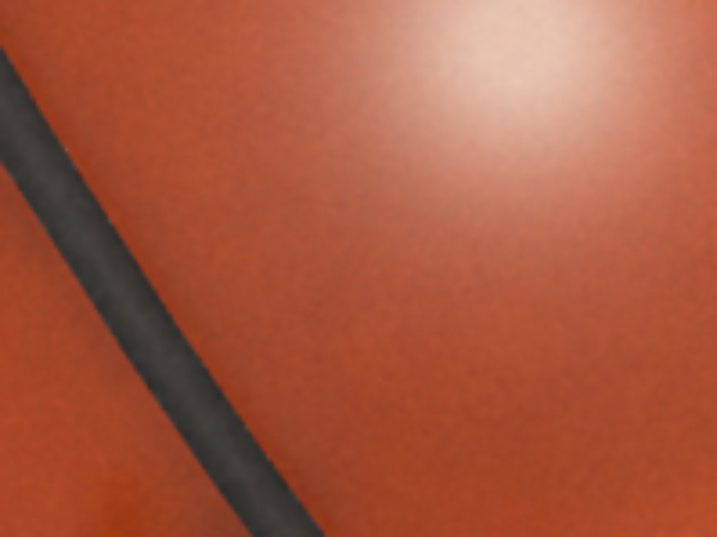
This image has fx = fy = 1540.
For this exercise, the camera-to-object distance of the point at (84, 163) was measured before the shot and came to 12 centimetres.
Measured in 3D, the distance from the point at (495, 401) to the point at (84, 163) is 4 centimetres.
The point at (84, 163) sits 12 centimetres from the camera.
